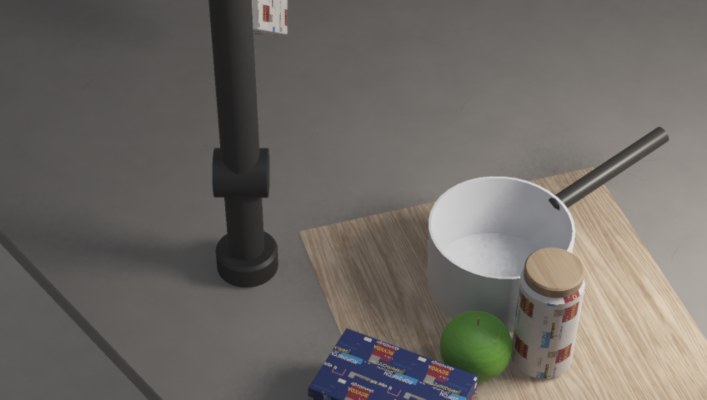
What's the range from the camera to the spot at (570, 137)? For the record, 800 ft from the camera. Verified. About 6.2 ft, going by the photo. Is 800 ft a typo?
